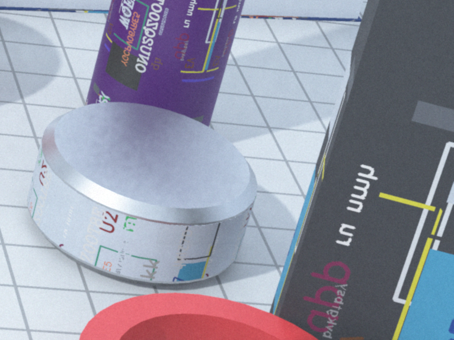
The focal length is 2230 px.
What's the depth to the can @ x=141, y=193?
~82.3cm
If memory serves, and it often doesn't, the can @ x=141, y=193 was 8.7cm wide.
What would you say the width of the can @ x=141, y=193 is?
~8.3cm
